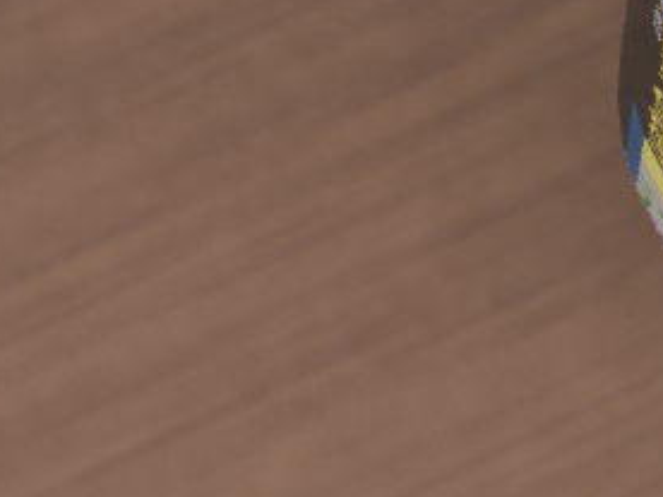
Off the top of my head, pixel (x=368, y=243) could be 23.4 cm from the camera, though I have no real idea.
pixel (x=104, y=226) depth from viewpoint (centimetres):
31.6
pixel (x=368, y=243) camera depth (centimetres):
31.3
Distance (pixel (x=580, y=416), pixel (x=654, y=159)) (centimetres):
3.6
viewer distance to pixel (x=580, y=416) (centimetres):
30.6
